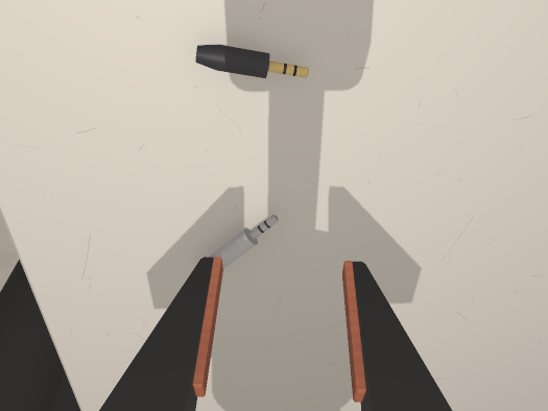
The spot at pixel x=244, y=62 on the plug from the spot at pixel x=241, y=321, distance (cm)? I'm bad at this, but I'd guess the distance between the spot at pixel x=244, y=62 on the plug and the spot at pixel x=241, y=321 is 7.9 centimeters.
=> 13.1 centimetres.
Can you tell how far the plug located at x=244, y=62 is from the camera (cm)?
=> 14.7 centimetres.
